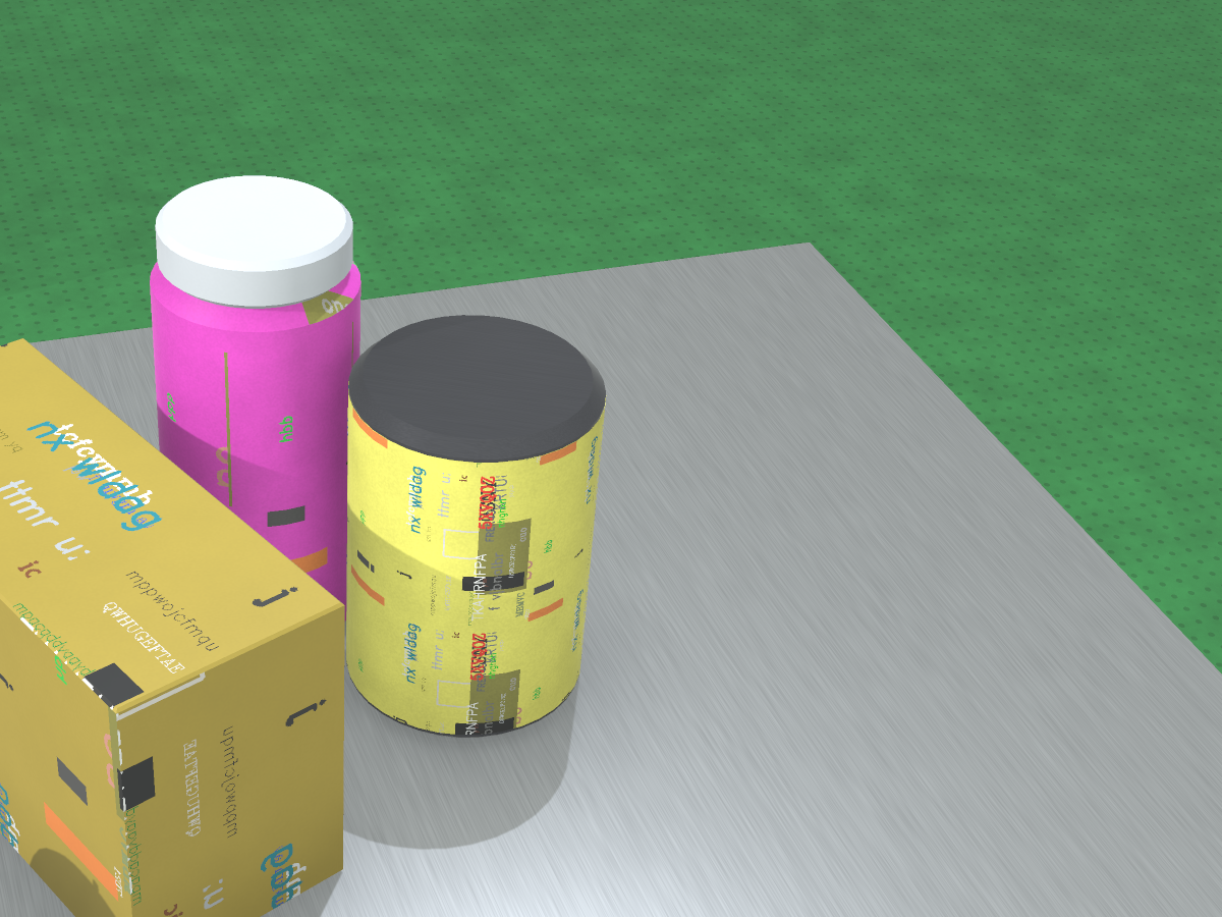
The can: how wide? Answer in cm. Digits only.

7.2

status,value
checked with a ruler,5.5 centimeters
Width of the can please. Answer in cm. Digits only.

5.5

